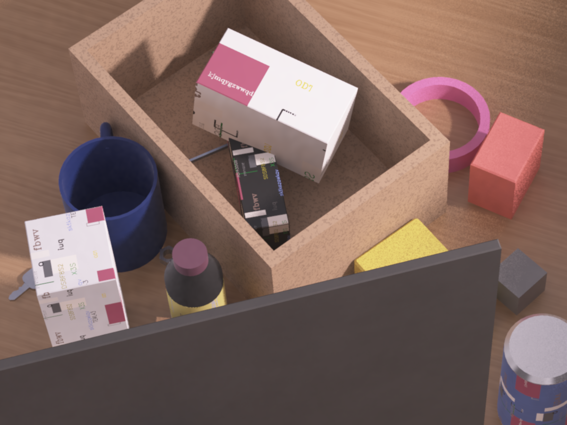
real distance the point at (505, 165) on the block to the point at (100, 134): 1.2 ft
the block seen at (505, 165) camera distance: 5.9 ft
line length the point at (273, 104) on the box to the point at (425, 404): 1.3 ft
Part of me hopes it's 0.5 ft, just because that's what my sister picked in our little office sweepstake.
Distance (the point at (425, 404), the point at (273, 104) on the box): 1.3 ft
